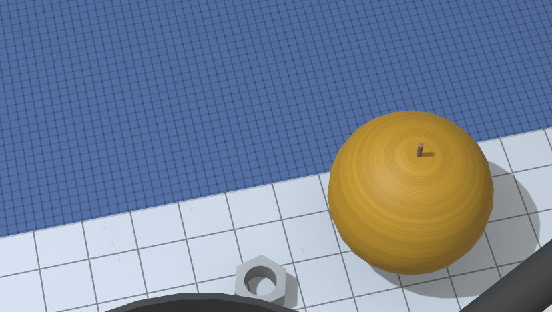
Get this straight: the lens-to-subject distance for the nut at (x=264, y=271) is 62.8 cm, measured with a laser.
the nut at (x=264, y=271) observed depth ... 62.8 cm
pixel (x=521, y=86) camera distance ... 152.5 cm
